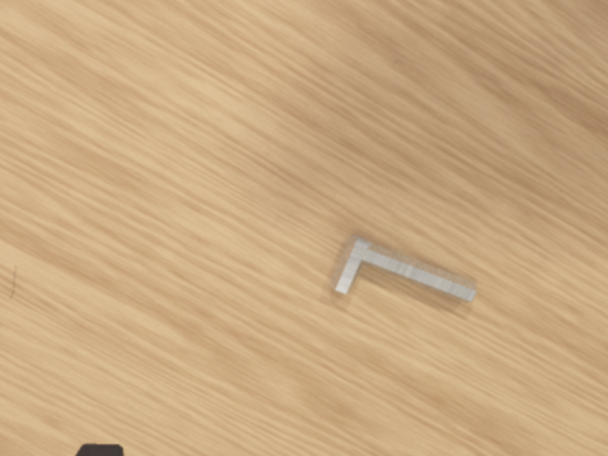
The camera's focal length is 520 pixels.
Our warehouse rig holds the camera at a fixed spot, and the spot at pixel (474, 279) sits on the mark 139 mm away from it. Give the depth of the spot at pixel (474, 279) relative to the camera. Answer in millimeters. 139 mm
